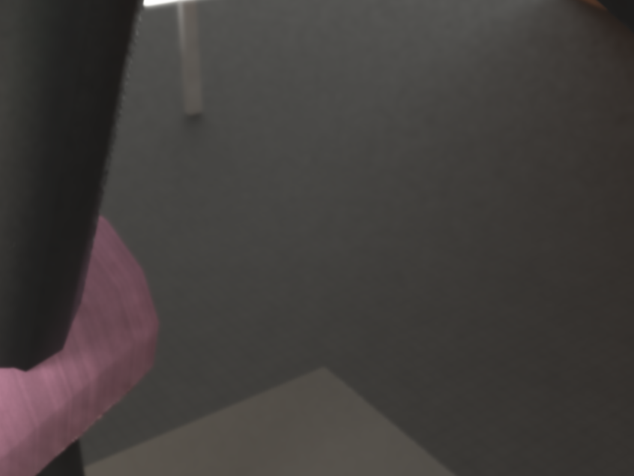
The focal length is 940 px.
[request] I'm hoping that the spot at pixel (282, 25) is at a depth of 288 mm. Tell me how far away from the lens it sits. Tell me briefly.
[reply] Roughly 4508 mm.
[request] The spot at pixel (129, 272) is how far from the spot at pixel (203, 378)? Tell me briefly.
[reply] That's roughly 1785 mm.
